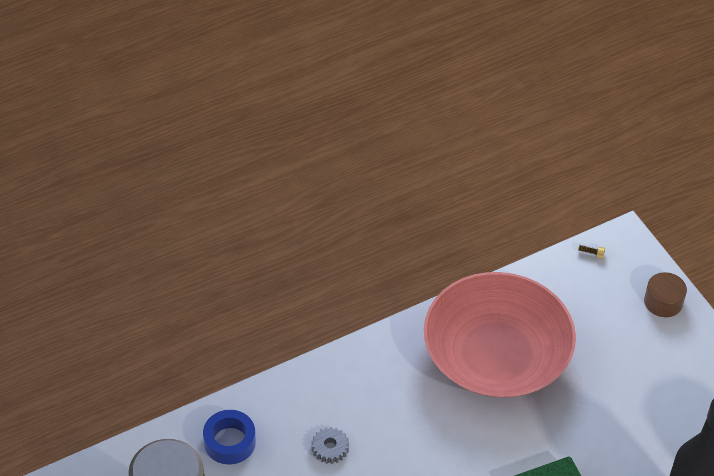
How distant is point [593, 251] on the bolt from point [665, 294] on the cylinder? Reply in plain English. Measured point to point, point [665, 294] on the cylinder and point [593, 251] on the bolt are 0.1 metres apart.
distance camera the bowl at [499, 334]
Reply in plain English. The bowl at [499, 334] has a depth from the camera of 1.77 metres.
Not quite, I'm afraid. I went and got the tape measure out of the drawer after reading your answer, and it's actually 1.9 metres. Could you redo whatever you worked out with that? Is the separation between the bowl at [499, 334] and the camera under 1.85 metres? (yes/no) no
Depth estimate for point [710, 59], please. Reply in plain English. Measured from the camera, point [710, 59] is 3.07 metres away.
